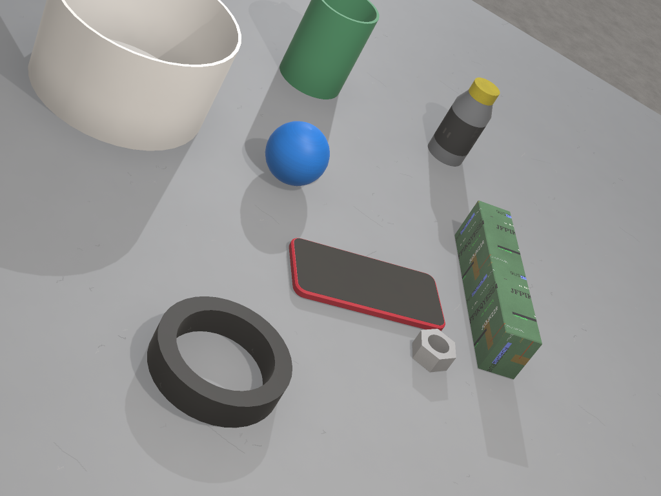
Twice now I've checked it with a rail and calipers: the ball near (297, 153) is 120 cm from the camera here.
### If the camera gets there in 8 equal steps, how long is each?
15 cm

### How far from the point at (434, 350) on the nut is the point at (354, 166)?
31.9 cm

